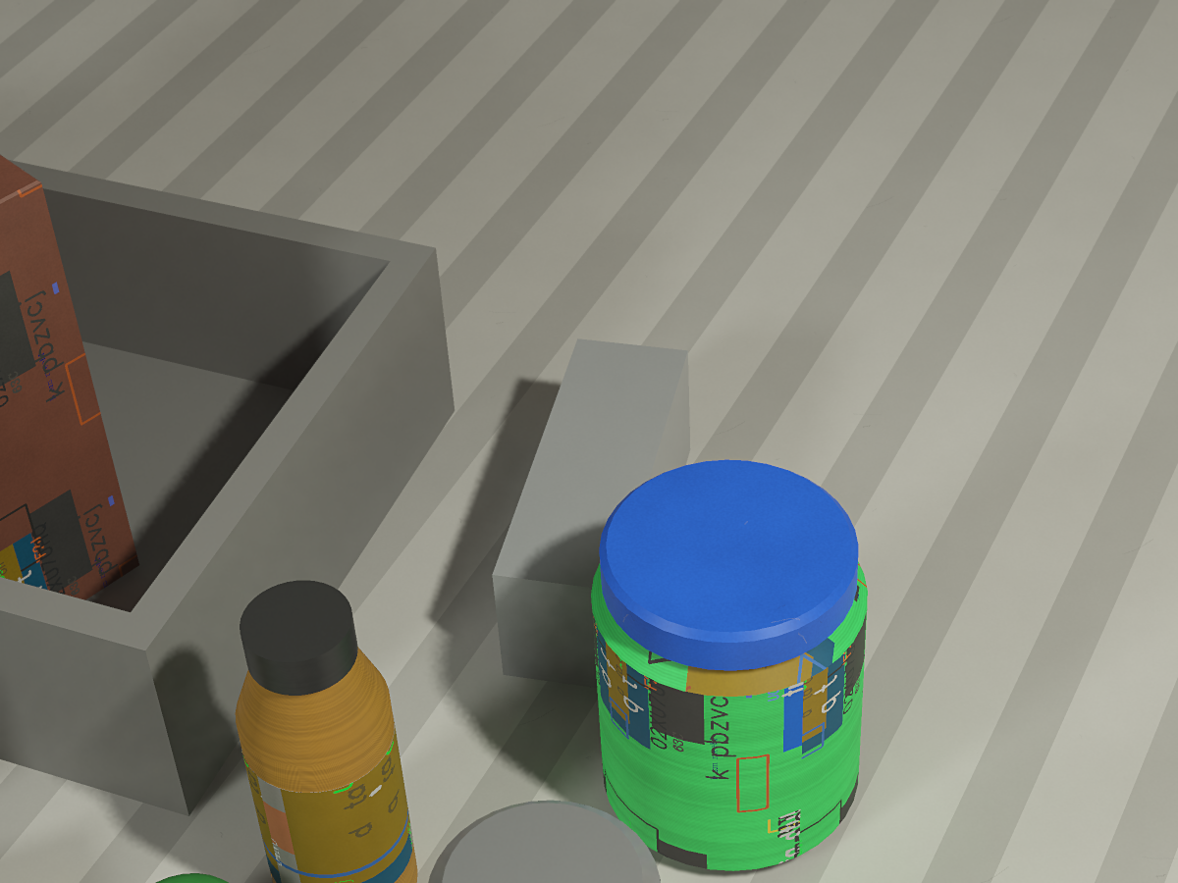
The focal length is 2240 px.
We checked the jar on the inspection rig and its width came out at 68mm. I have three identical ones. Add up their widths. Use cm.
Going by the figure you gave, it's 20.4 centimeters.
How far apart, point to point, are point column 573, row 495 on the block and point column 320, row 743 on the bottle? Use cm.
Measured in 3D, the distance from point column 573, row 495 on the block to point column 320, row 743 on the bottle is 13.8 centimeters.
